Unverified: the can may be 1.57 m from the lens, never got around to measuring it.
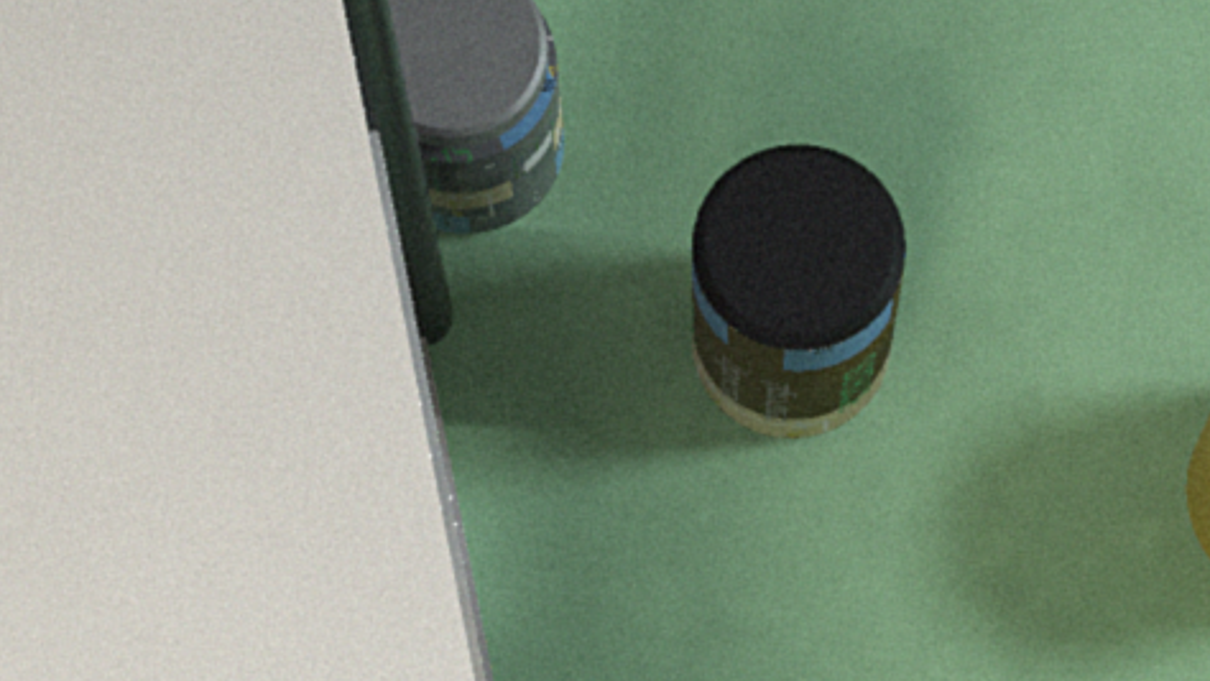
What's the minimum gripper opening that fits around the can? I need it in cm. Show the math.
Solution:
Depth ≈ 135.8 cm
Endpoints: (693, 290), (899, 290)
Apparent span = 899 - 693 = 206 px
Focal length ≈ 4430 px
Real span = depth * apparent span / focal length = 135.8 * 206 / 4430 = 6.3 cm
